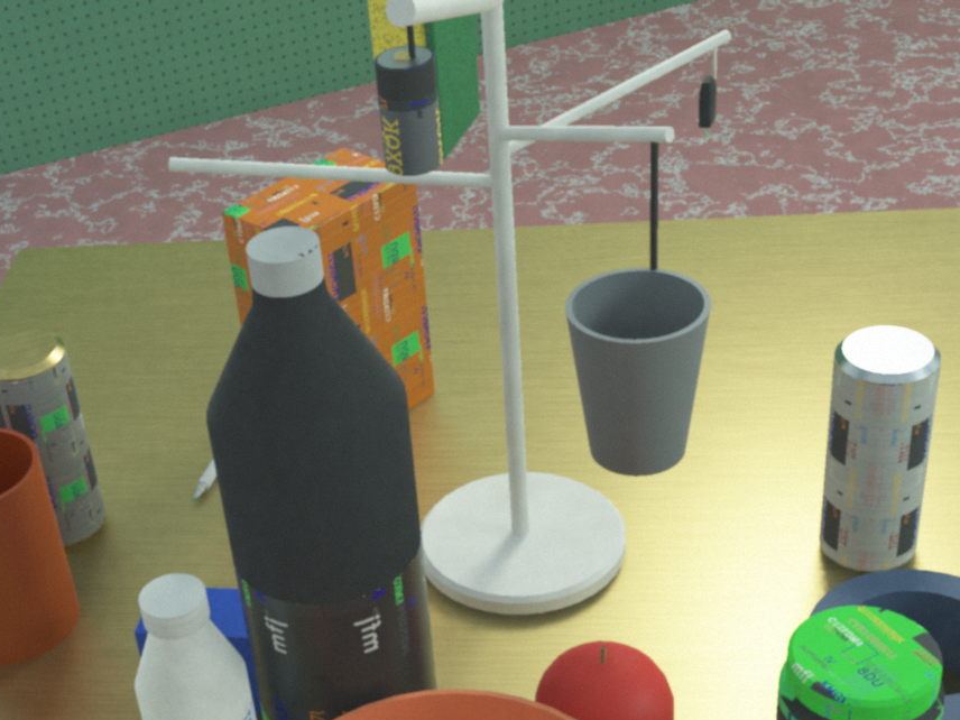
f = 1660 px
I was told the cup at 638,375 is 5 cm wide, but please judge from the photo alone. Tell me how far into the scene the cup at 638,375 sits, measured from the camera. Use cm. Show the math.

Real size ~ 5.6 cm
Edges: (577, 372), (699, 372)
Size in pixels = 699 - 577 = 122 px
Distance = focal length * real size / size in pixels = 1660 * 5.6 / 122 = 76.2 cm
